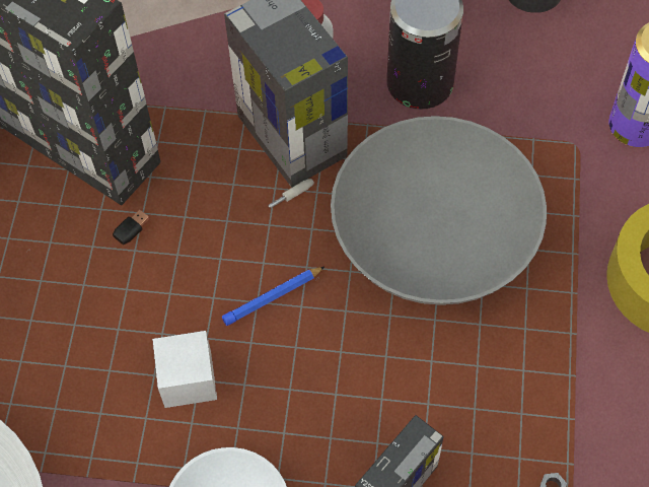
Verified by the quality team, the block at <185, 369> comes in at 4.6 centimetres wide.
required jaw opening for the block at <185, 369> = 4.6 centimetres
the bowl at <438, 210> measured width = 18.2 centimetres
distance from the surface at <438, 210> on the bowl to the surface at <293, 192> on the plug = 13.5 centimetres
